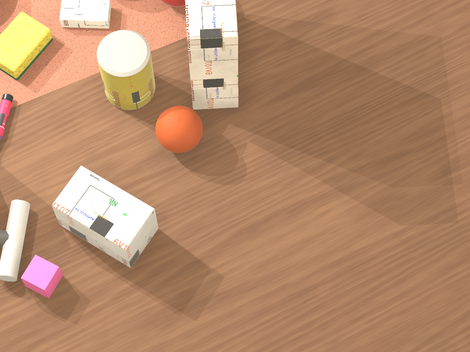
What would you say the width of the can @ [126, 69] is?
Somewhere near 0.07 metres.
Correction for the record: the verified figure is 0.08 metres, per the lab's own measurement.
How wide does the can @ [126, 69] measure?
It's 0.08 metres.
